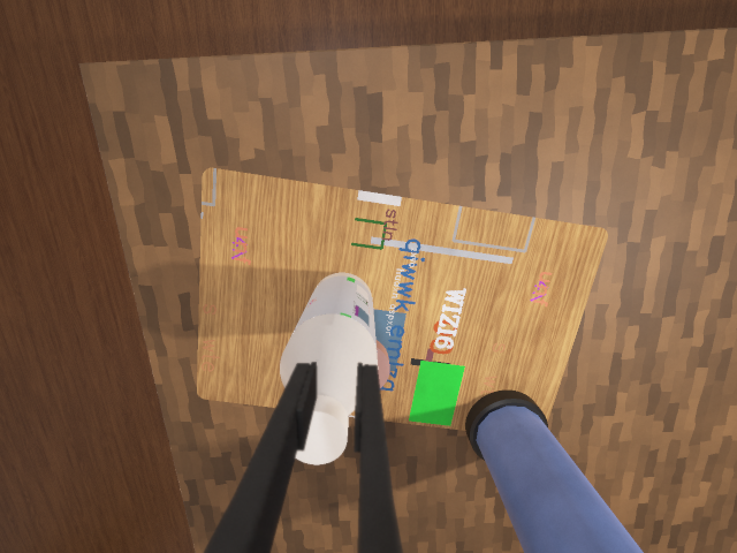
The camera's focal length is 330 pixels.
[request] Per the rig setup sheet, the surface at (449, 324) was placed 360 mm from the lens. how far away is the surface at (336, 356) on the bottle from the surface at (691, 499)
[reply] 545 mm
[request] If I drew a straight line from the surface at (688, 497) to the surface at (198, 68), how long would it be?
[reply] I get 739 mm.
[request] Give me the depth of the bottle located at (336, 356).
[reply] That's 191 mm.
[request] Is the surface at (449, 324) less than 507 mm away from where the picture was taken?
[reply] Yep
